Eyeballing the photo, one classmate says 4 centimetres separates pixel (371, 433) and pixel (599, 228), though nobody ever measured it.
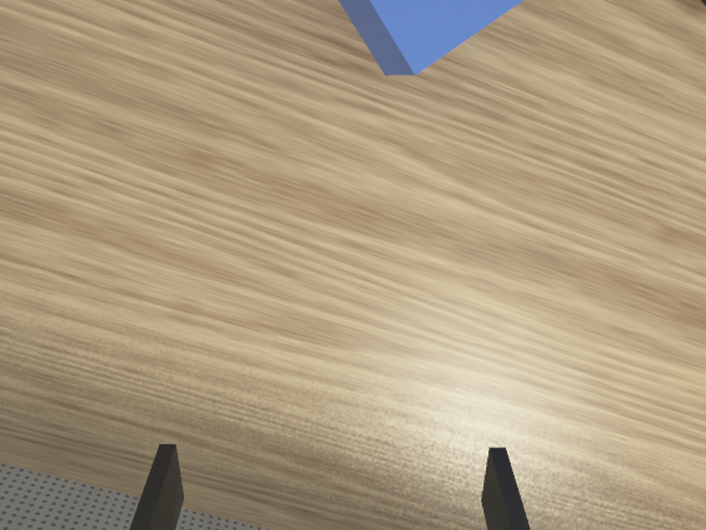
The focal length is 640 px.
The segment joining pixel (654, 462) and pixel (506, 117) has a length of 21.2 centimetres.
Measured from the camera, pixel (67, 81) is 27.2 centimetres away.
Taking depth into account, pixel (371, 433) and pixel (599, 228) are 15.6 centimetres apart.
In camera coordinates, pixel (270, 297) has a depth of 30.9 centimetres.
